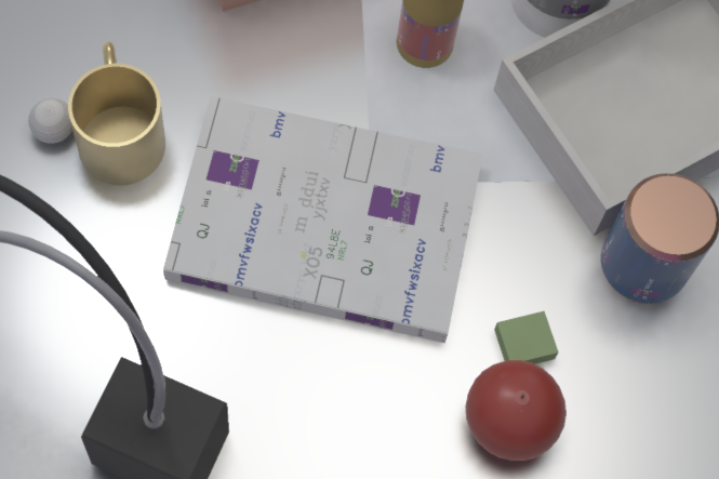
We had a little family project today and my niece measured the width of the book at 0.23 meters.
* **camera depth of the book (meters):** 1.88
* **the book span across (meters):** 0.23
